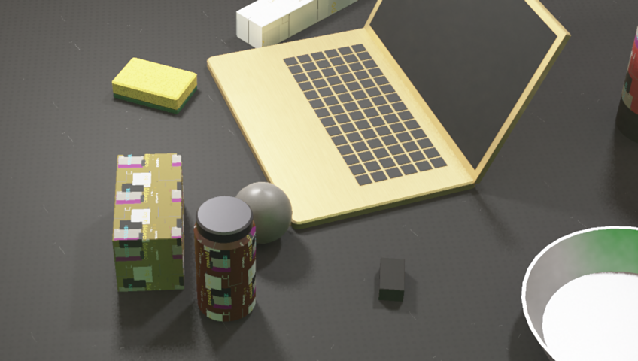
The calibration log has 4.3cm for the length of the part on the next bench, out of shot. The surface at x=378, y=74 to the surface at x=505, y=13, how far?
~21.9cm
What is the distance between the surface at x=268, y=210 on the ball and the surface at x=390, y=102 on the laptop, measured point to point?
~29.4cm
